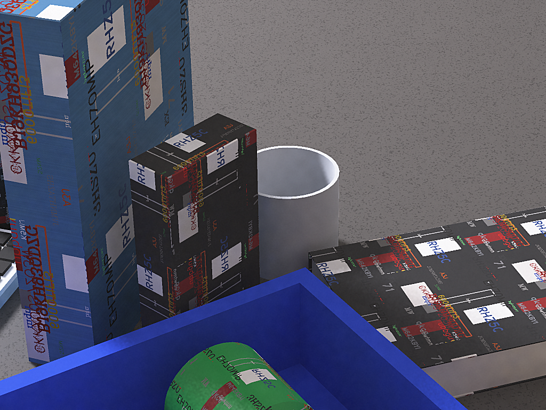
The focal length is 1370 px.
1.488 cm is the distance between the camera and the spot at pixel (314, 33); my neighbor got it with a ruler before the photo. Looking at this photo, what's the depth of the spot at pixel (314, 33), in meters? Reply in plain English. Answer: I think there's been a mix-up: it looks like 1.488 metres, not 1.488 cm.
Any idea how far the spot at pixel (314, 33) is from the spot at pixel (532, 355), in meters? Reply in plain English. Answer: Around 0.606 metres.
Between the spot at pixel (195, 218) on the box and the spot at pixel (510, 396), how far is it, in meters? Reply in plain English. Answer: Approximately 0.259 metres.
